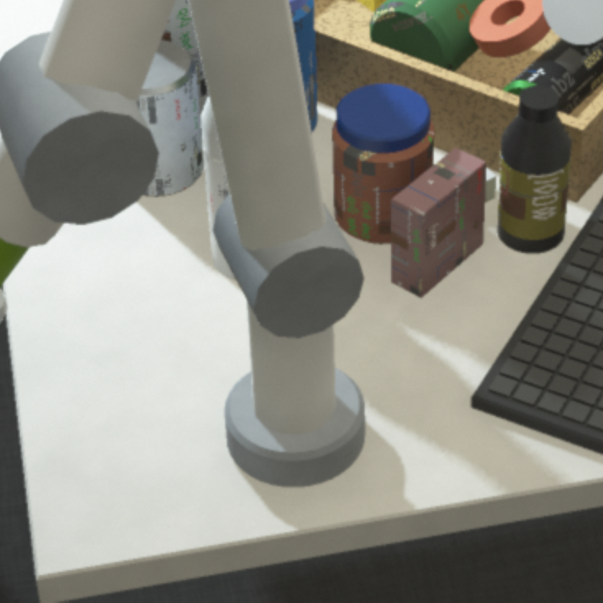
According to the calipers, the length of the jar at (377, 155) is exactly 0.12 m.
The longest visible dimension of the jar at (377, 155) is 0.12 m.
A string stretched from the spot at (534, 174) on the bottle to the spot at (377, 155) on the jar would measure 0.12 m.
